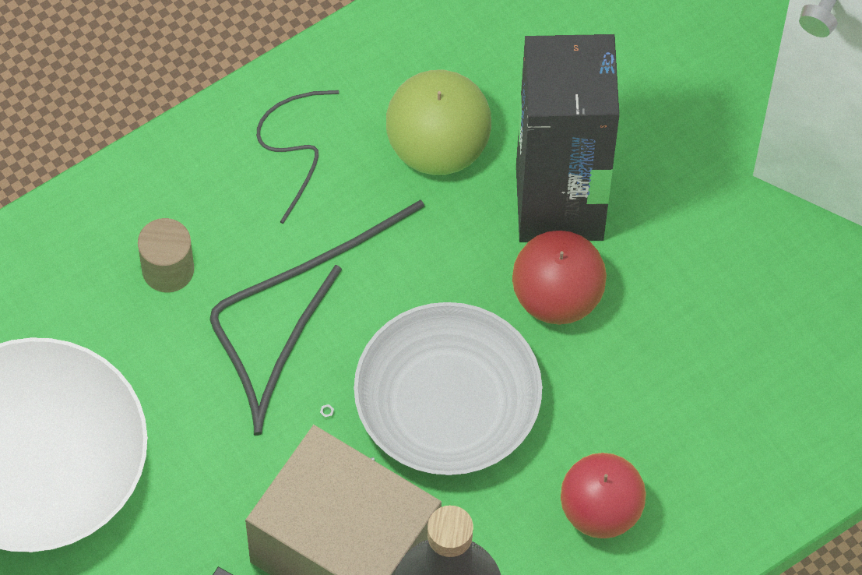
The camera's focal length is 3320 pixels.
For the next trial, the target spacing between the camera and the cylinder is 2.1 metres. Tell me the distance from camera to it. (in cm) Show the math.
Real size ≈ 4.0 cm
Endpoints: (140, 258), (192, 251)
Apparent size = √((192 − 140)² + (258 − 251)²) = 52 px
Distance from the camera = focal length × real size / apparent size = 3320 × 4.0 / 52 = 255.4 cm
